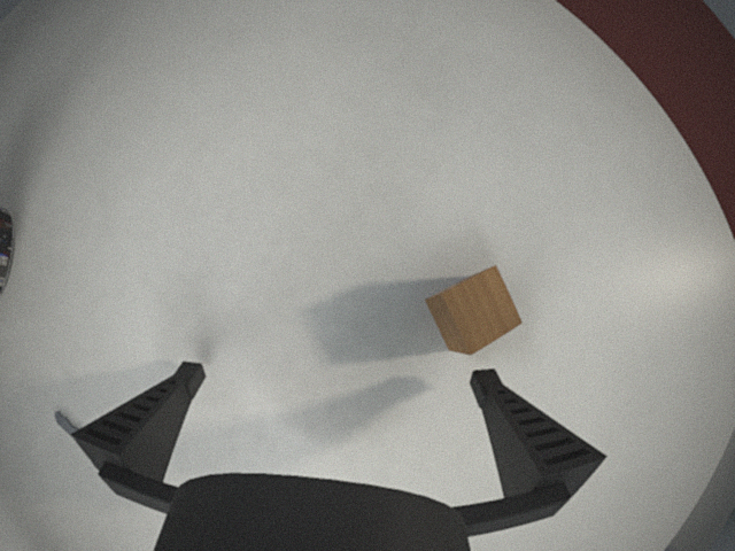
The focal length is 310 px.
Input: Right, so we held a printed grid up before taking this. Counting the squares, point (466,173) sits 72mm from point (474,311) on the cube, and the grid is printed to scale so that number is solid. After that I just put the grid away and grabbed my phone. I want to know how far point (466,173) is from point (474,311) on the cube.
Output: I get 72mm.
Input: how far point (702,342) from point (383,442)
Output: I get 260mm.
